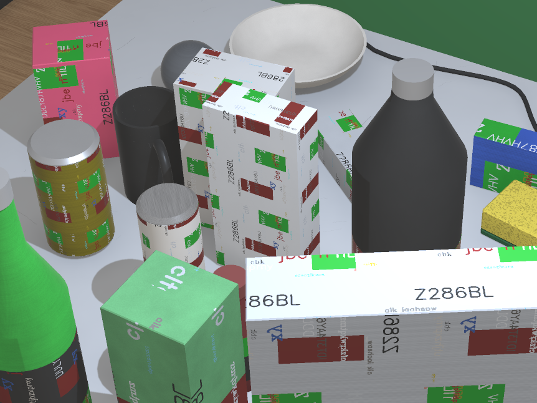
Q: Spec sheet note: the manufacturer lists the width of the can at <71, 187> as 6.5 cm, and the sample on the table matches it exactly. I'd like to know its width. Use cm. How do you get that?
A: True size = 6.5 cm (as stated)
So the width is 6.5 cm.
